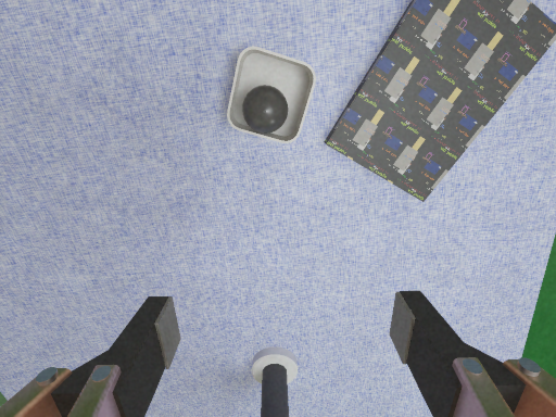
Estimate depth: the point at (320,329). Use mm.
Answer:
539
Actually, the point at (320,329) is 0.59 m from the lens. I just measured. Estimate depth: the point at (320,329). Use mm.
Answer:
590
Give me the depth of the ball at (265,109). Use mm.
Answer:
358
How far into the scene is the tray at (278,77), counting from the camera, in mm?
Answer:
400
